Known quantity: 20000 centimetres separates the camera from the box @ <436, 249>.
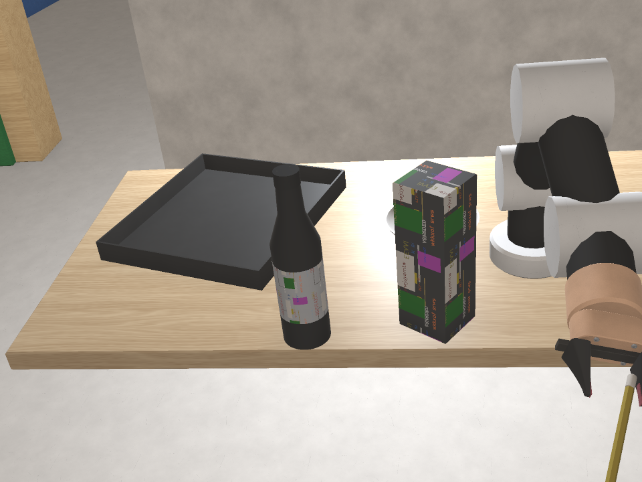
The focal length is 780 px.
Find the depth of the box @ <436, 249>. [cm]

20000 centimetres can't be right. It looks like about 87.6 centimetres.

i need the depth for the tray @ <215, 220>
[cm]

124.2 centimetres.

